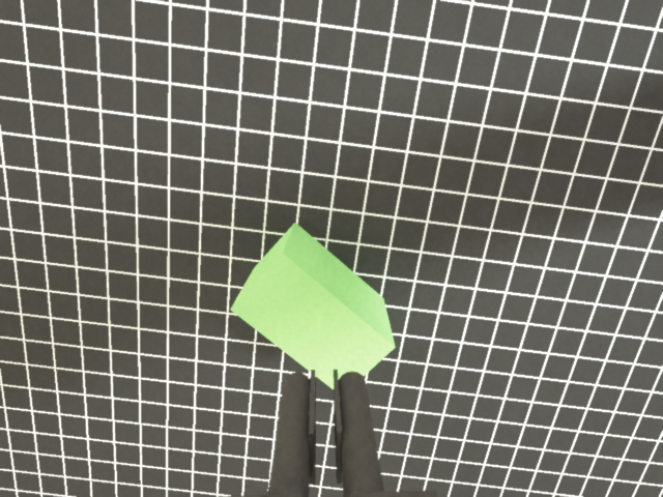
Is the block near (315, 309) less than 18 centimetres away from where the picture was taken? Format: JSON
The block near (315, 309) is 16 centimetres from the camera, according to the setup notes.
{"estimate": true}
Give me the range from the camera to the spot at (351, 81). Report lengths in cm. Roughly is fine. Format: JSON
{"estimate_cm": 18}
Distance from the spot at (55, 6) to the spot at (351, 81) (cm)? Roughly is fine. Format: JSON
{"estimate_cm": 13}
